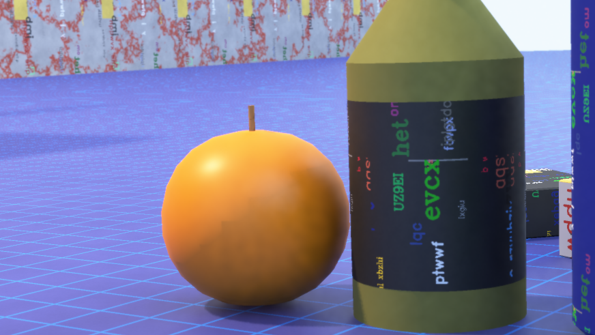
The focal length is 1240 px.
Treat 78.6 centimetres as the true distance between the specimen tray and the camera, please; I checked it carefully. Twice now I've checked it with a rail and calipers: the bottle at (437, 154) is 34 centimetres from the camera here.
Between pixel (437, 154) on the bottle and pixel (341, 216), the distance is 4.9 centimetres.
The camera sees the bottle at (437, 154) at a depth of 34 centimetres.
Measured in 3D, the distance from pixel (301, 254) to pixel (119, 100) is 142.2 centimetres.
